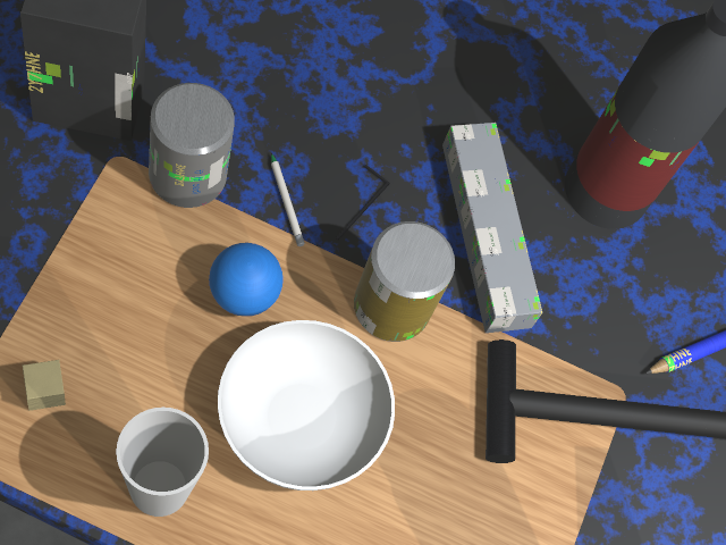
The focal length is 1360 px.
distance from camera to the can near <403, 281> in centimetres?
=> 116.8 centimeters.
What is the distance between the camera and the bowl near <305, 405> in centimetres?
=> 121.9 centimeters.
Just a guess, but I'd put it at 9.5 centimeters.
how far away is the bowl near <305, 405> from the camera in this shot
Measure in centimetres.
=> 121.9 centimeters.
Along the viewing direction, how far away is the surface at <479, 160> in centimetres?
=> 131.2 centimeters.
